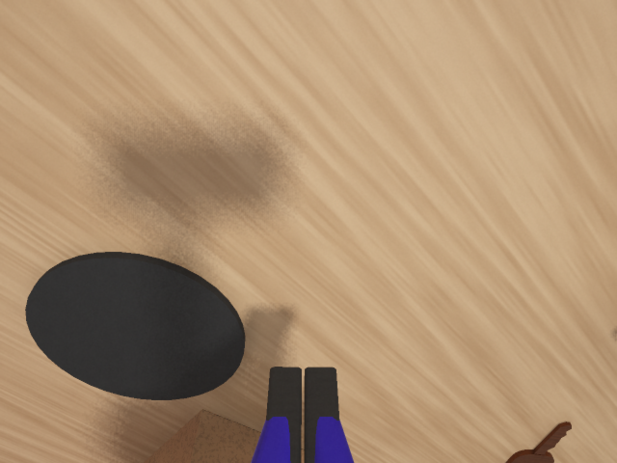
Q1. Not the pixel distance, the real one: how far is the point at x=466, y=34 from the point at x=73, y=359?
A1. ~22.3 centimeters

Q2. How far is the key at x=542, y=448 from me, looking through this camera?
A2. ~27.2 centimeters

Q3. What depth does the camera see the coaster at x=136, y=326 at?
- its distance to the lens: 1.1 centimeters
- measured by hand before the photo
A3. Roughly 21 centimeters. The 1.1 centimeters figure must have the wrong number or unit.

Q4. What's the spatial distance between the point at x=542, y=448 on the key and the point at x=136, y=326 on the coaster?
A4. ~24.3 centimeters

